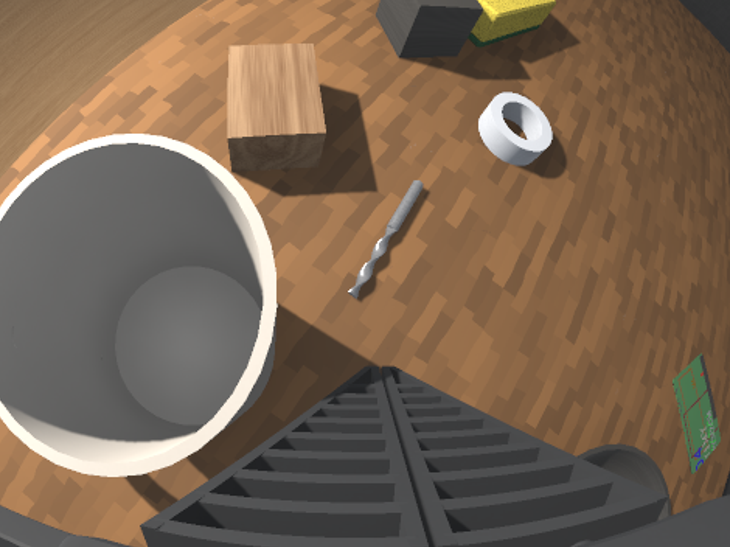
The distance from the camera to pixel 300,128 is 188 mm.
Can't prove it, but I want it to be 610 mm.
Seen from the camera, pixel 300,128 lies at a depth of 188 mm.
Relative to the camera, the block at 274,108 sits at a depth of 188 mm.
